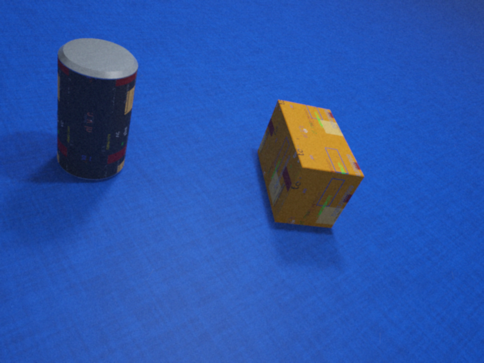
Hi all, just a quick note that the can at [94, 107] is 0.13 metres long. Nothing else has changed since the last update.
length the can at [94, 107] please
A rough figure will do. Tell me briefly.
The span of the can at [94, 107] along its longest direction is 0.13 metres.
